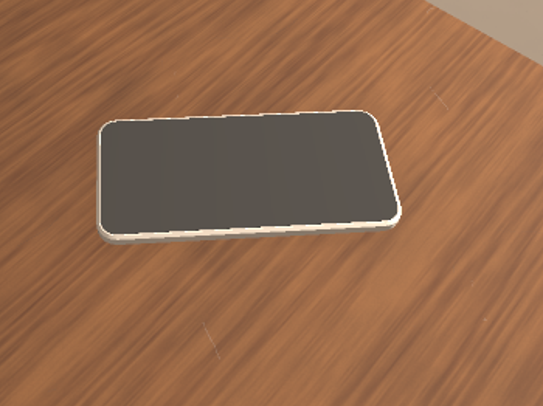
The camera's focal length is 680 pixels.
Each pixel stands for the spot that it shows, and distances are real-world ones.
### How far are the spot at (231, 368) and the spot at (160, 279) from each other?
0.053m

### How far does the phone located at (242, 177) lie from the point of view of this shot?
0.341m

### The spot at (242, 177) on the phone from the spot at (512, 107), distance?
0.164m

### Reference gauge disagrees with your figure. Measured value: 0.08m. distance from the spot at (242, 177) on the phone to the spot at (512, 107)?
0.08m

